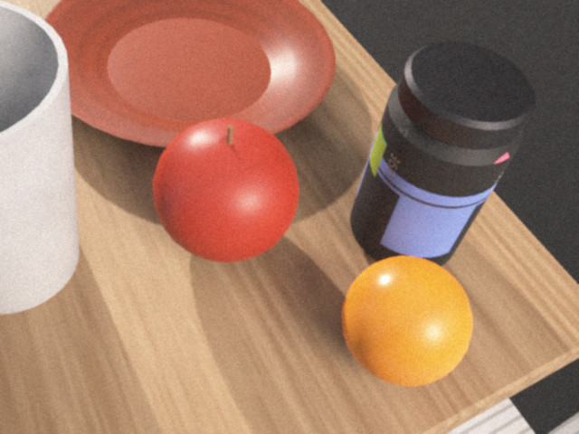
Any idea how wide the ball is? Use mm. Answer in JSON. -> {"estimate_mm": 54}
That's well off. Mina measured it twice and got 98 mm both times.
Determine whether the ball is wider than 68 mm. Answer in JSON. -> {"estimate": true}
